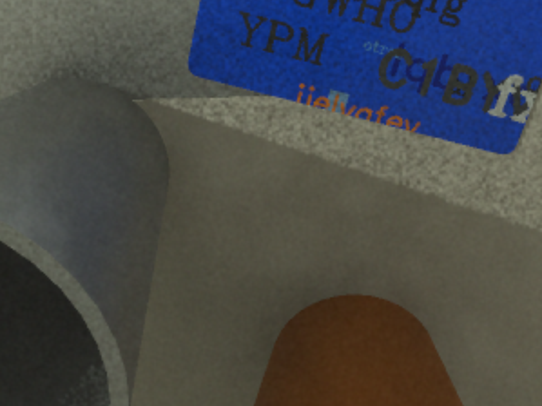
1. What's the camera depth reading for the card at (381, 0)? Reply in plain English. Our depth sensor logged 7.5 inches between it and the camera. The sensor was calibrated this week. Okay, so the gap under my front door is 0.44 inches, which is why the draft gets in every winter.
7.5 inches, going by the figure you gave.
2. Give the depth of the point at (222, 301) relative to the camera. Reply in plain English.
That's 9 inches.
